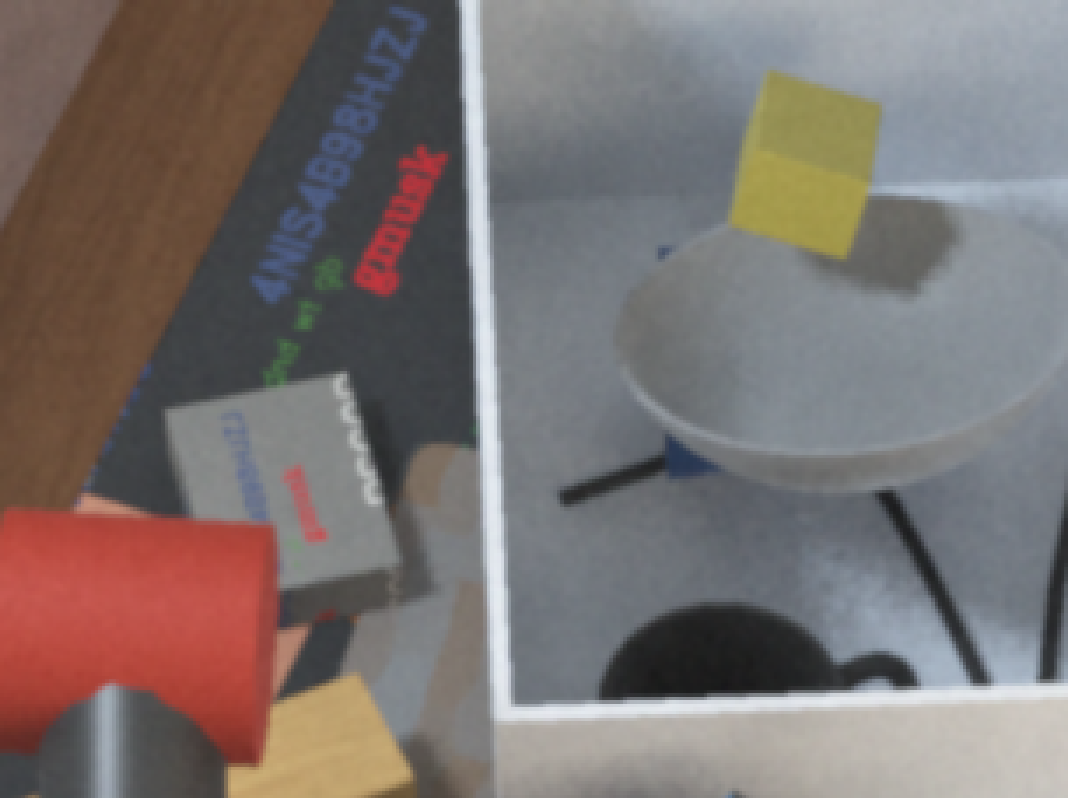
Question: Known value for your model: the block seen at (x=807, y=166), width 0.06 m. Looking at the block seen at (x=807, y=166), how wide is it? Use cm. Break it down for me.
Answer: Real size ≈ 6.0 cm (your figure)
There's nothing to calculate: the width is 6.0 cm.
